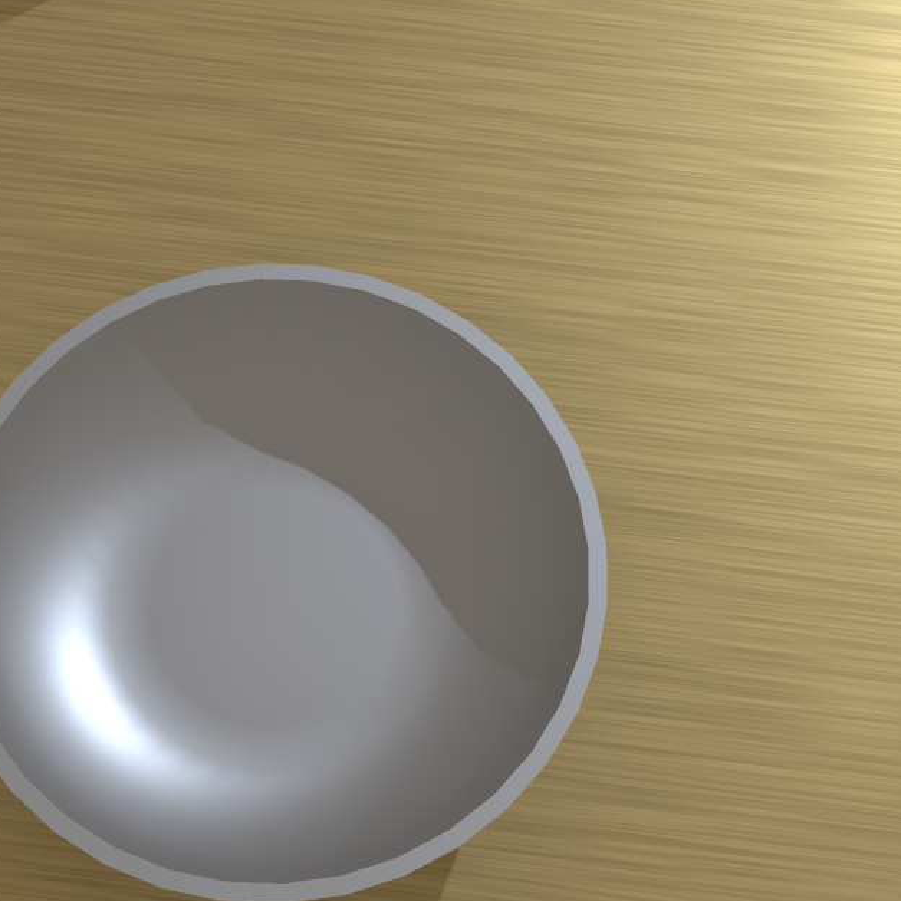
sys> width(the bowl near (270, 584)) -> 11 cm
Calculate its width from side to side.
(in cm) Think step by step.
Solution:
Real span ≈ 11.0 cm, as given
There's nothing to calculate: the width is 11.0 cm.
